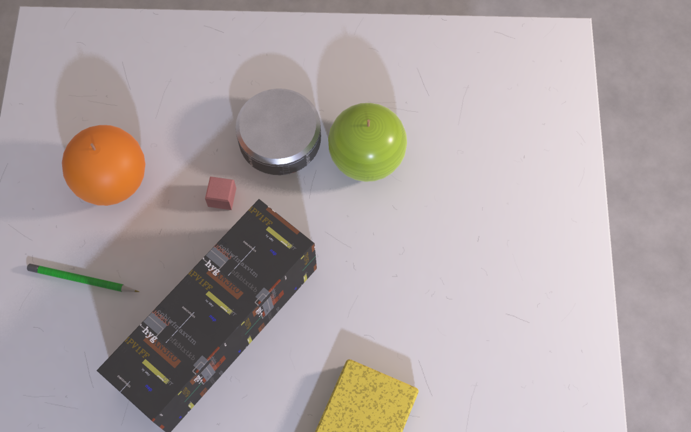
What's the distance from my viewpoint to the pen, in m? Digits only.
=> 0.884
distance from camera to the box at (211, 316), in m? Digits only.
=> 0.8
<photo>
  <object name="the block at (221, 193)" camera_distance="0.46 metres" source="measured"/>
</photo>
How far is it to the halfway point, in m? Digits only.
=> 0.23
